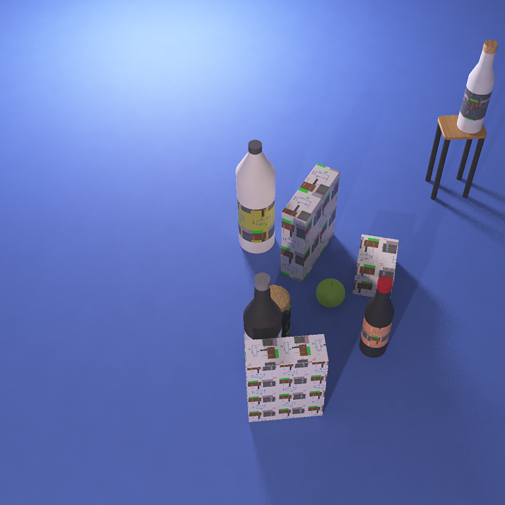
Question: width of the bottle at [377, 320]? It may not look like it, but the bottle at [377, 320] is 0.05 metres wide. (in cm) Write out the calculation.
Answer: Actual size: about 5.0 cm, as given
No estimate is needed, so the answer is 5.0 cm.
